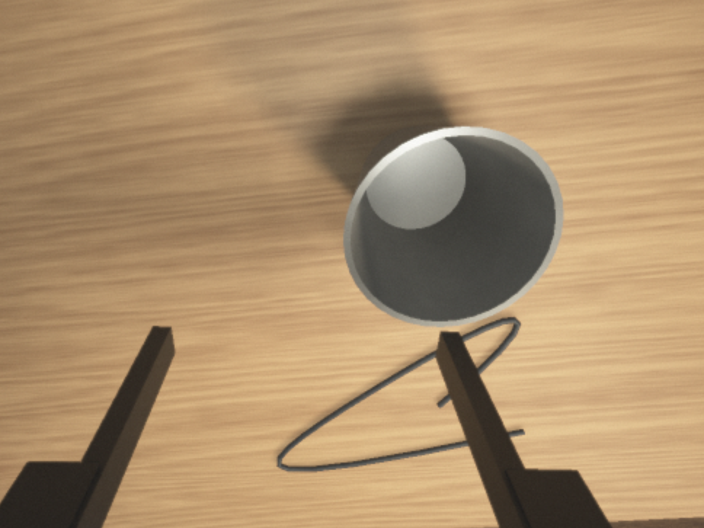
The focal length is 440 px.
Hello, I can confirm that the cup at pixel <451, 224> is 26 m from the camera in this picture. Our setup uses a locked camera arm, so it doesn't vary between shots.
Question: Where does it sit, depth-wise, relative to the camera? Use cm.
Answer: About 25.6 centimeters, going by the photo. Is 26 m a typo?

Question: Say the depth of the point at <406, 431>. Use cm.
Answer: 34.7 centimeters.

